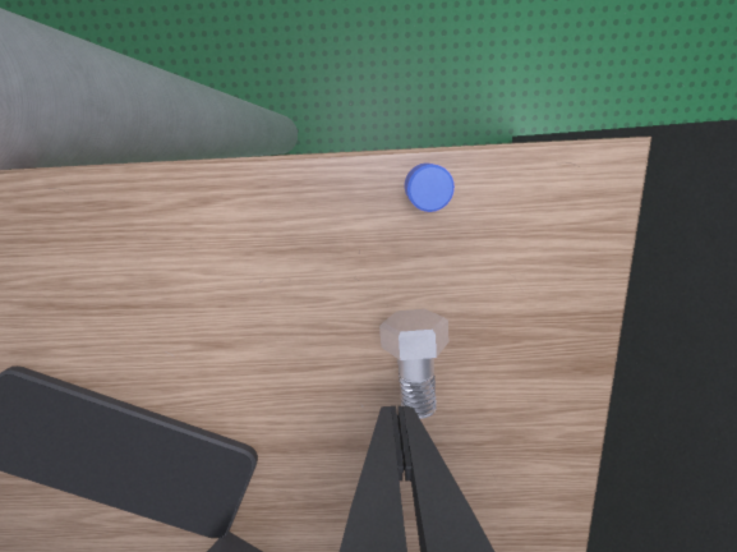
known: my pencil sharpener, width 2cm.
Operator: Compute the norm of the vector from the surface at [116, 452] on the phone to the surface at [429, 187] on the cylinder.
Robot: ~24.5cm
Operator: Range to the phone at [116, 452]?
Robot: ~25cm
